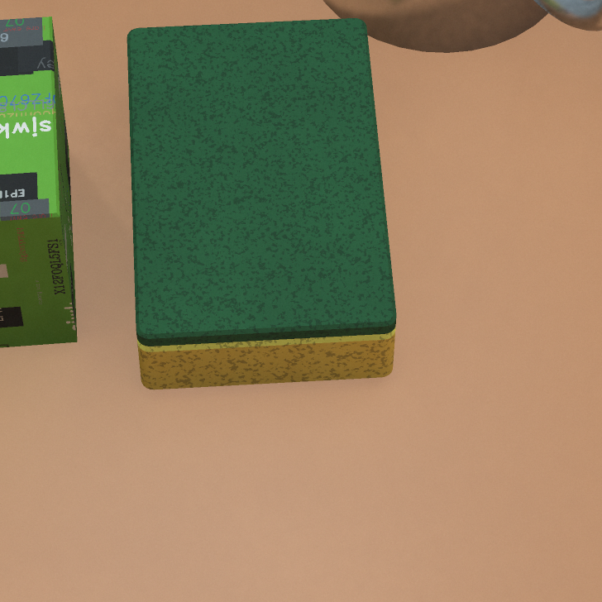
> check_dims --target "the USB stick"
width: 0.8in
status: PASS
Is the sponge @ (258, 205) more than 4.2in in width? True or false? False
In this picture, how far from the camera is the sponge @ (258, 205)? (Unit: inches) Around 27.5in
